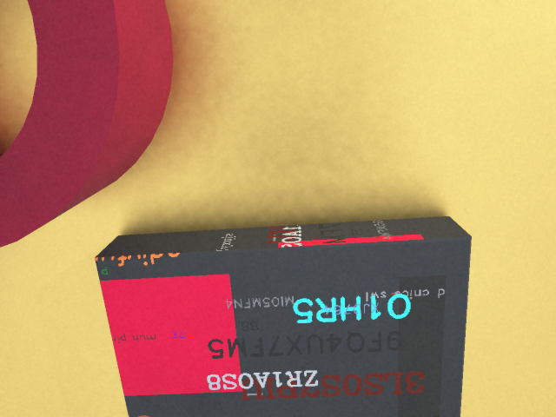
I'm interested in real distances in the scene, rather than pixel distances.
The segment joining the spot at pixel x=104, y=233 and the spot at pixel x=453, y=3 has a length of 15 cm.
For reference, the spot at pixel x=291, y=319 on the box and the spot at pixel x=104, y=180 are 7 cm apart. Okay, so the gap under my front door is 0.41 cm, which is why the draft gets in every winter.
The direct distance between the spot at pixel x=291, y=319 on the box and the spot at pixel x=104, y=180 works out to 7 cm.
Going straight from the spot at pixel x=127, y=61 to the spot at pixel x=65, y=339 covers 12 cm.
